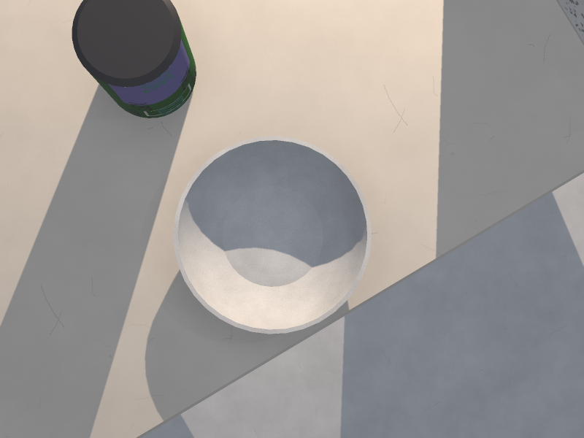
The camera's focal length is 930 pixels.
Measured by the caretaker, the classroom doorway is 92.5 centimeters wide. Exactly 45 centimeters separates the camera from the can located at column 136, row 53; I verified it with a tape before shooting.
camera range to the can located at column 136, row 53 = 45 centimeters.
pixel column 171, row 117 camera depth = 54.8 centimeters.
